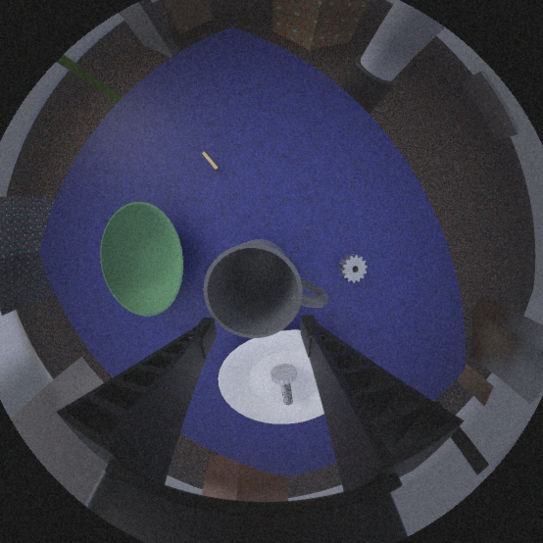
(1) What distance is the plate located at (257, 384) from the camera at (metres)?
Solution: 0.274
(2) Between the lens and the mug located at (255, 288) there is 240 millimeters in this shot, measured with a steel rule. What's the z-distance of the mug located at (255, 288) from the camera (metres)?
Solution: 0.24
